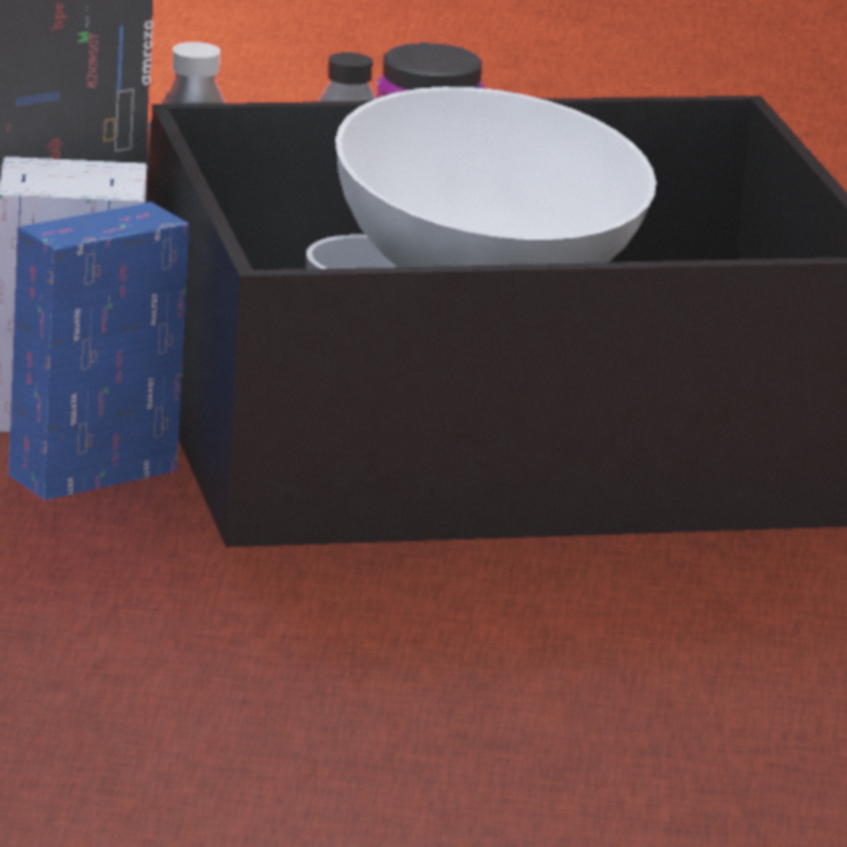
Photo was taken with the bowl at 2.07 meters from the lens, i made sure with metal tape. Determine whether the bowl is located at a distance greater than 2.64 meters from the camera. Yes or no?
no

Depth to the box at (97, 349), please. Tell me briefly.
1.95 meters from the camera.

